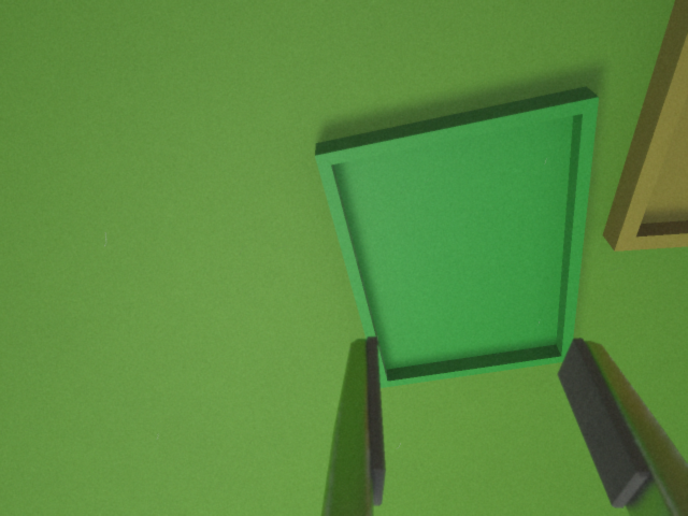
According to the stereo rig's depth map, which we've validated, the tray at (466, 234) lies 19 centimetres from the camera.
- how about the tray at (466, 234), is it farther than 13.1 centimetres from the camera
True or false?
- True
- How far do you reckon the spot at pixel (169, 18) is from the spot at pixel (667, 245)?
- ~19.1 centimetres
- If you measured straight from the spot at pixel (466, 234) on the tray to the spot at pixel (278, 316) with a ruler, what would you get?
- ~9 centimetres
